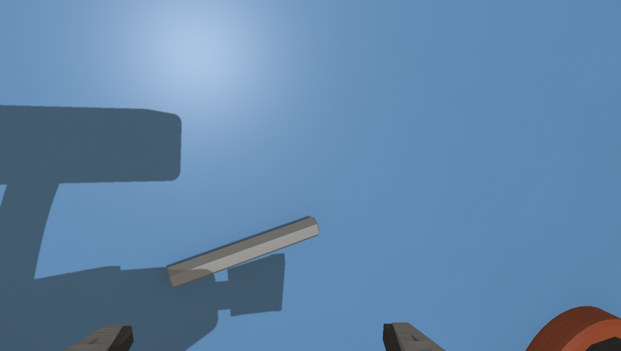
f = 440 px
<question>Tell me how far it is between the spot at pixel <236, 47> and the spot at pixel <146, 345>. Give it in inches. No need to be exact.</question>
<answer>Roughly 5 inches in a straight line.</answer>
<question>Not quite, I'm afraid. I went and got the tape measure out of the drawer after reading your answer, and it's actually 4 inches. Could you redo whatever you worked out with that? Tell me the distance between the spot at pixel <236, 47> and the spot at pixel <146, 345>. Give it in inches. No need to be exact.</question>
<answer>It comes to 4 inches.</answer>
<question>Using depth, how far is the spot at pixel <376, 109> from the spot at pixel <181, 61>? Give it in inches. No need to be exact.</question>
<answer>I get 3 inches.</answer>
